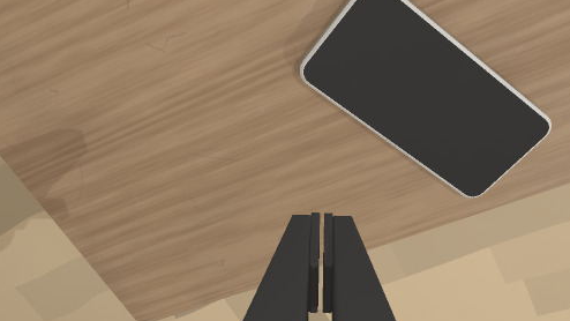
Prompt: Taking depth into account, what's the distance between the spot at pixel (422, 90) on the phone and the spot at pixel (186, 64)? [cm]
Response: 13.8 centimeters

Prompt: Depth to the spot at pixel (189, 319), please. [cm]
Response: 40.4 centimeters

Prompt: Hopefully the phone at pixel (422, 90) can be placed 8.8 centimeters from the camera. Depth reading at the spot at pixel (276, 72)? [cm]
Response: 30 centimeters

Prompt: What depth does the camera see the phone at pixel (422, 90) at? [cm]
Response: 29.2 centimeters

